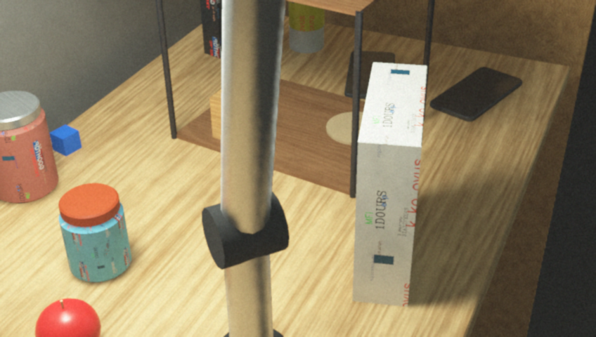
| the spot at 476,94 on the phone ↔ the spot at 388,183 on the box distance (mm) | 506 |
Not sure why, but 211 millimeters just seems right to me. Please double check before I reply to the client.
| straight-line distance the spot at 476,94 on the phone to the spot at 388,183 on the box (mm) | 506 |
